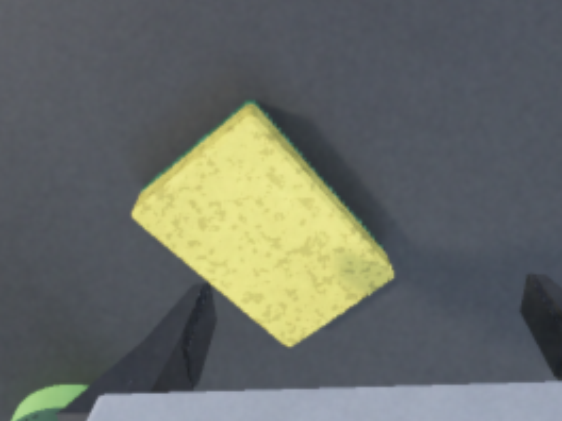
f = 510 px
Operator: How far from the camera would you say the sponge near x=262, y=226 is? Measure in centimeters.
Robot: 21
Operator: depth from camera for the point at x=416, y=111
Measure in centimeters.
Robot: 21.5
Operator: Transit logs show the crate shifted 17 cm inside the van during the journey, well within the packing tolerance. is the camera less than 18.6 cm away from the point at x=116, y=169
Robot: no
